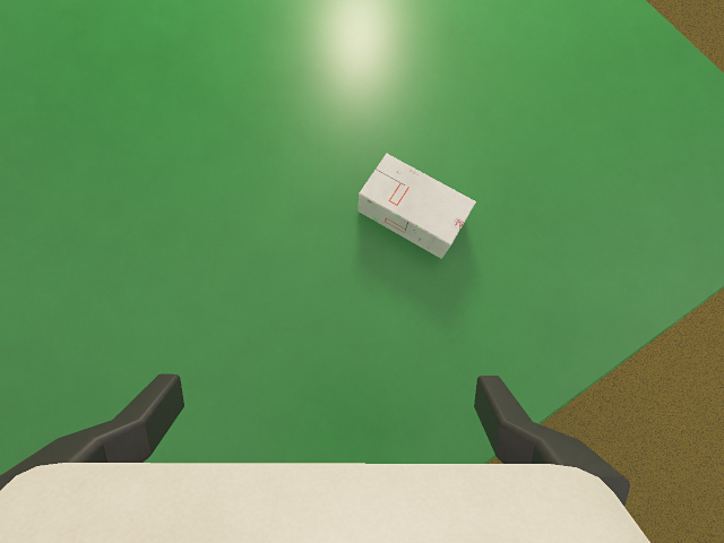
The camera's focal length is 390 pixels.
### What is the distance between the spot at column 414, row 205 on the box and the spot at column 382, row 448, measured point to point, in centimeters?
18.1 centimeters

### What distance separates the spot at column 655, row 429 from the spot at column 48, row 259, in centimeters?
148 centimeters

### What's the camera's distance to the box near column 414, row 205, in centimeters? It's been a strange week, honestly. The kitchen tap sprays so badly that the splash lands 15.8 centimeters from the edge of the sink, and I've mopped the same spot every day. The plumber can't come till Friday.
30.1 centimeters

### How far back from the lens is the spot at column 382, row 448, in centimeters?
28.1 centimeters

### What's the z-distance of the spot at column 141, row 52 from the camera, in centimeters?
37.7 centimeters

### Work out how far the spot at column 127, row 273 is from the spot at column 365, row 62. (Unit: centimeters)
28.8 centimeters

